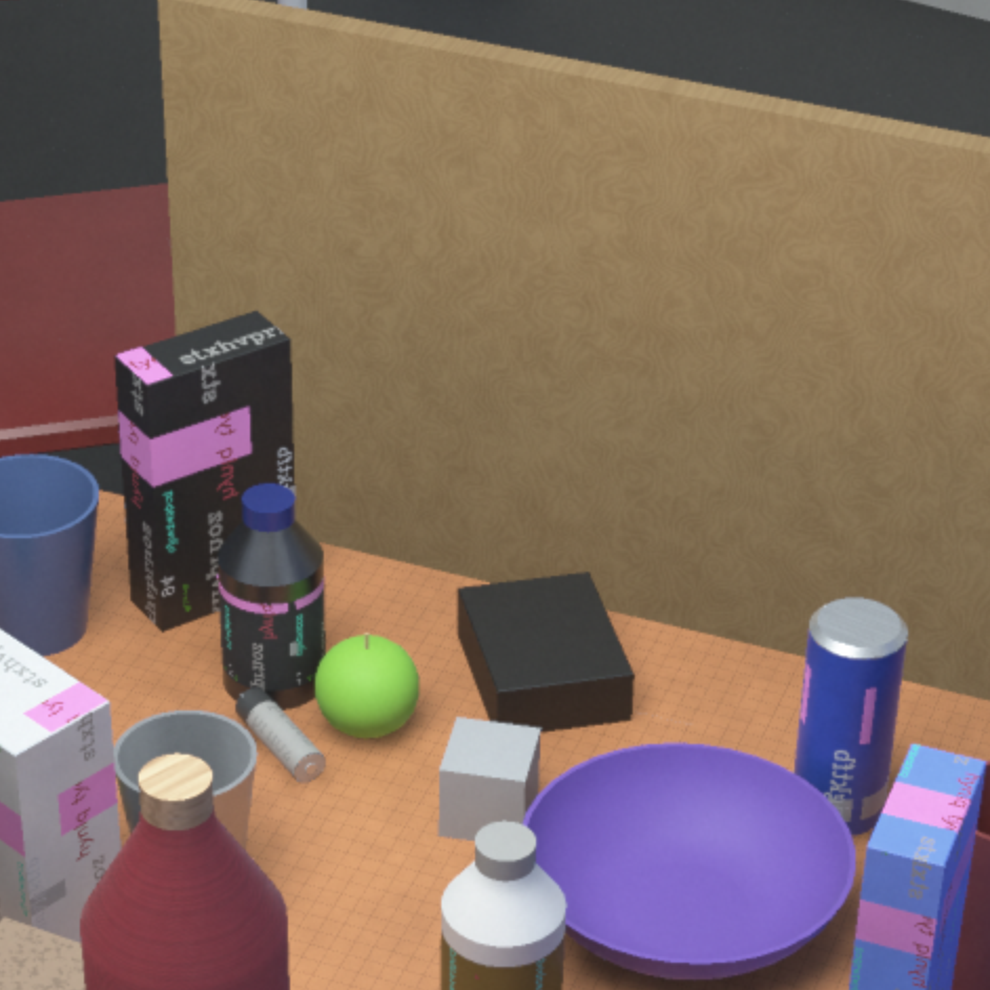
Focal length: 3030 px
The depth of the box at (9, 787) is 4.9 ft.
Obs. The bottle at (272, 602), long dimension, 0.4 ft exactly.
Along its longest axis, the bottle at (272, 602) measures 0.4 ft.
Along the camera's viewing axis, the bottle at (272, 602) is 5.2 ft out.
